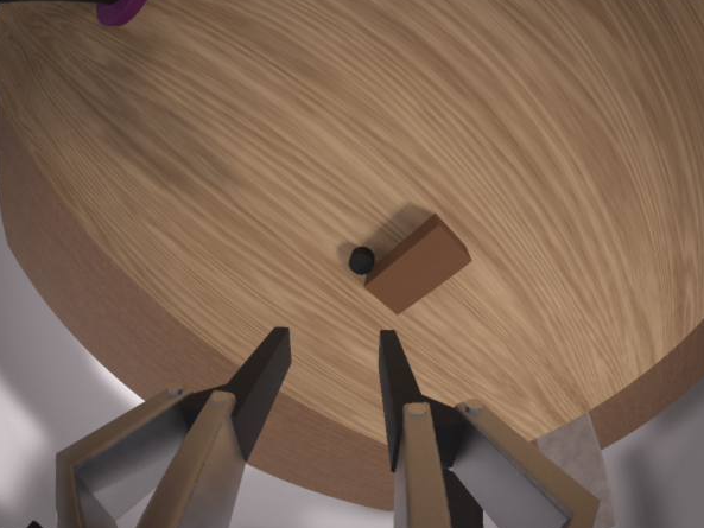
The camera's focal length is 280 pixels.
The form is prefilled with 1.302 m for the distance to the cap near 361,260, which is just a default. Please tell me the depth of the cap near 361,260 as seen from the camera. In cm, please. 23.5
